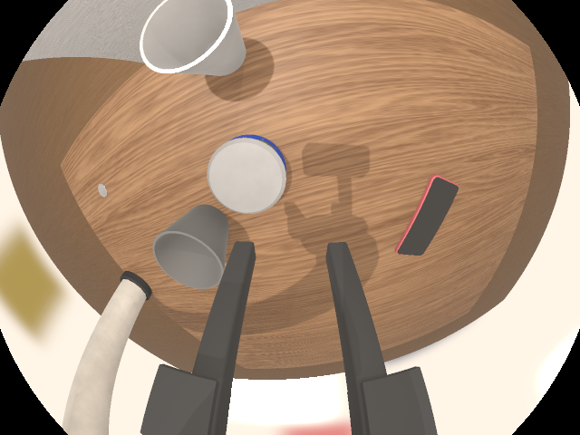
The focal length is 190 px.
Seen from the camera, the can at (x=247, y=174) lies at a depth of 18.7 cm.
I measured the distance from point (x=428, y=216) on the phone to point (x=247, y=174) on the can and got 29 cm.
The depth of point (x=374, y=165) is 23.6 cm.
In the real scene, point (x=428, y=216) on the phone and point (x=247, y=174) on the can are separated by 29 cm, point to point.
